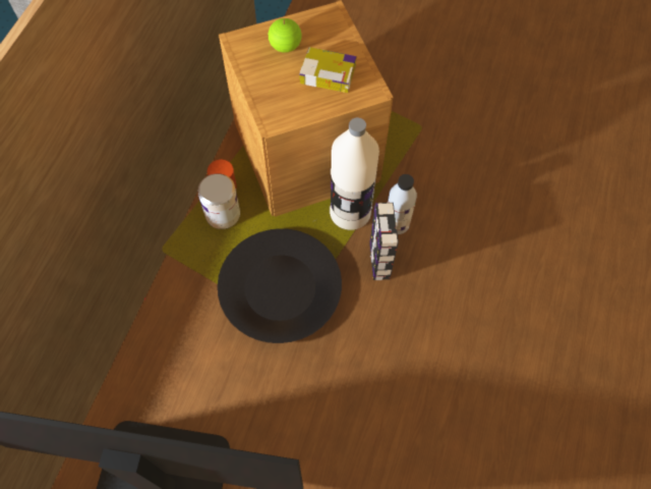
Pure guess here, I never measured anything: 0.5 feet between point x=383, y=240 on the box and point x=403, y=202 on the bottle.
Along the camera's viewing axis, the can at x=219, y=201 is 4.5 feet out.
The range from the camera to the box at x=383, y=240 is 4.1 feet.
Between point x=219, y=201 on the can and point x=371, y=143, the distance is 1.1 feet.
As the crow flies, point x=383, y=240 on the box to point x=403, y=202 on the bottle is 0.4 feet.
